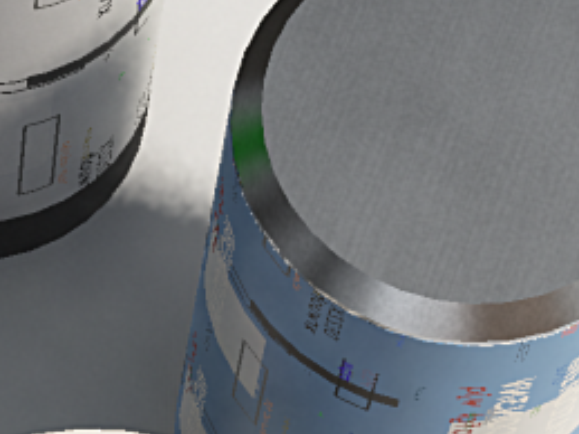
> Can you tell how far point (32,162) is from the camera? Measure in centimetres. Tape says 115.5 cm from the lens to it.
115.5 cm
